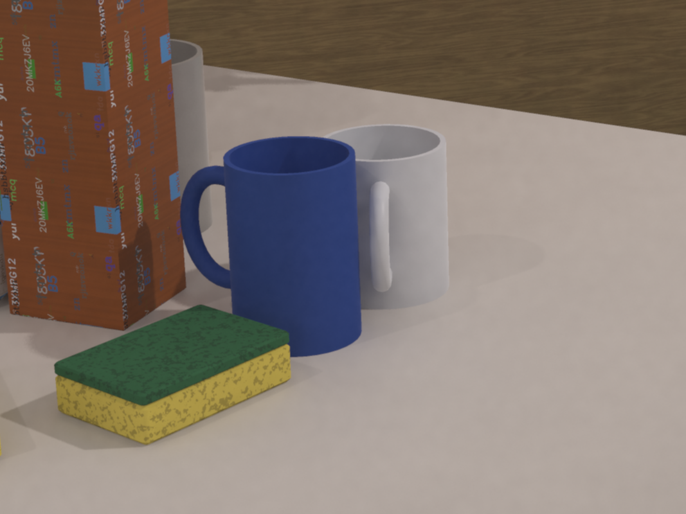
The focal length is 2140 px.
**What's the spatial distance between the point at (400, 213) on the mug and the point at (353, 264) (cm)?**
5.2 cm

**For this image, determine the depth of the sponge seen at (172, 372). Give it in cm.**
101.2 cm

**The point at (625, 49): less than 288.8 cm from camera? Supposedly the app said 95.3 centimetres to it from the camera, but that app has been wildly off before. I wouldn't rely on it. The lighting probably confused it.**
no

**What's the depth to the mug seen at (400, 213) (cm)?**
113.5 cm

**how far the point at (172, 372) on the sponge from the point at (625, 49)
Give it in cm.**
307.3 cm

